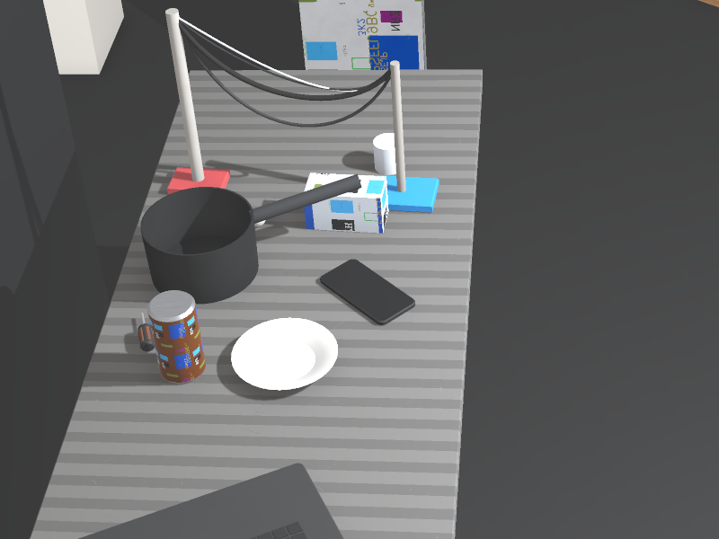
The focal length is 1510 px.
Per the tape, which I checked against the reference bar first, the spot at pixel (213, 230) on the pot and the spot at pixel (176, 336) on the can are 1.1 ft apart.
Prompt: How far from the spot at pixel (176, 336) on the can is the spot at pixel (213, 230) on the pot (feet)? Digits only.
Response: 1.1

